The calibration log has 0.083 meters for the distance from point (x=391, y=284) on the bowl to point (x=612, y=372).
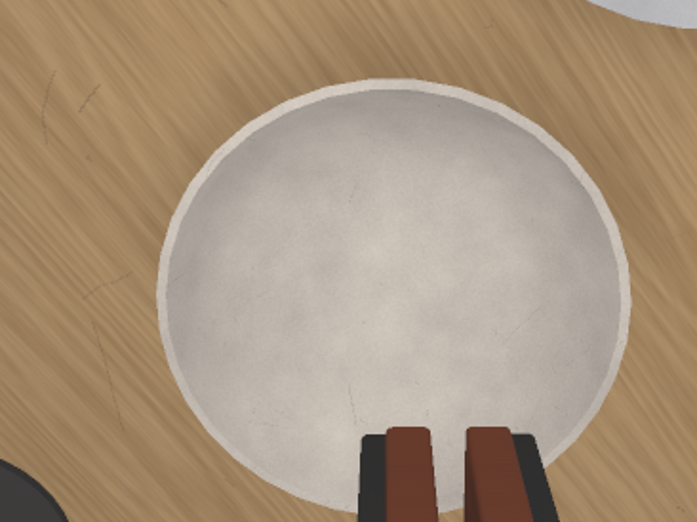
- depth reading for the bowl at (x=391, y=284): 0.314 meters
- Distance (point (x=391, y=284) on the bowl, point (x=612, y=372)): 0.083 meters
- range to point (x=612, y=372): 0.273 meters
